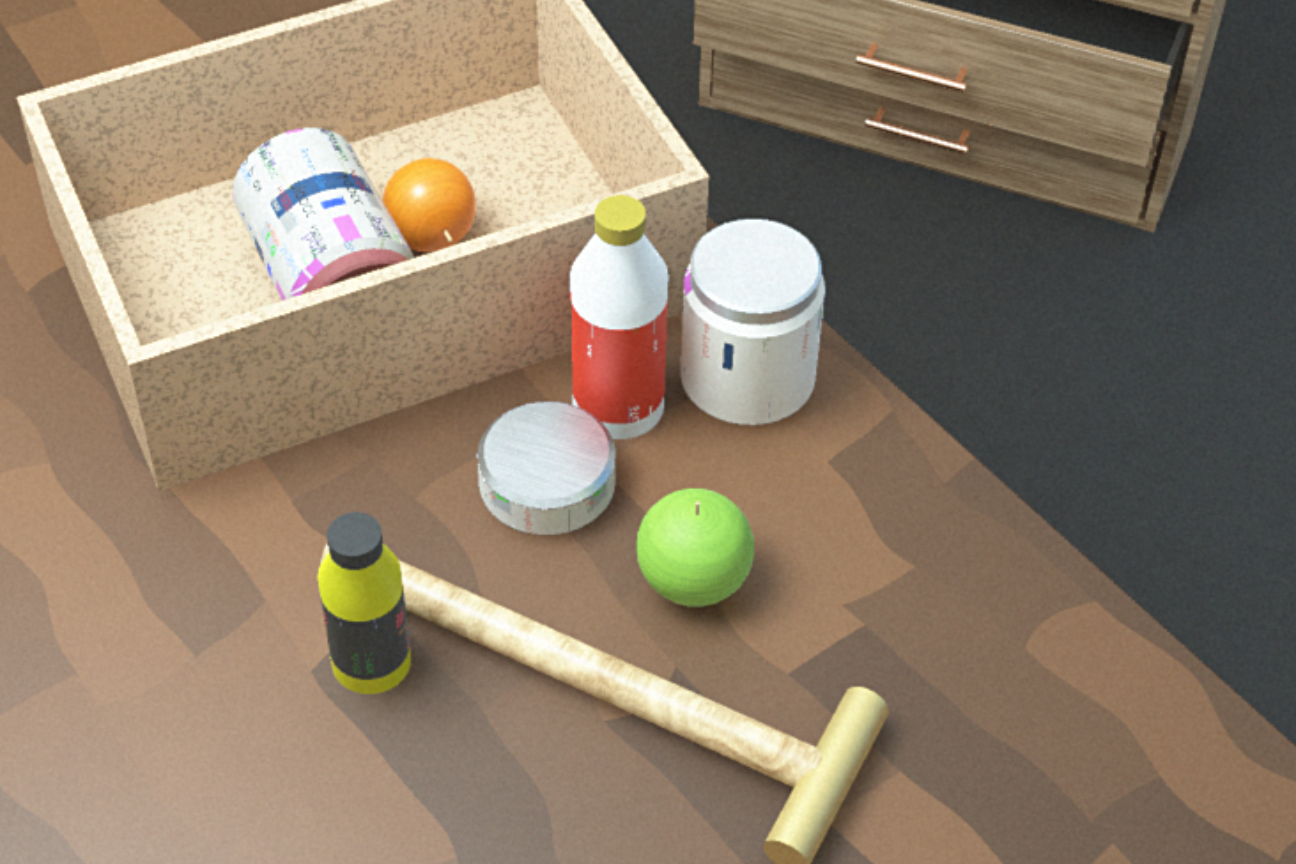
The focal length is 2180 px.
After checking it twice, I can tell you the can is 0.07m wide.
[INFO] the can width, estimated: 0.07m
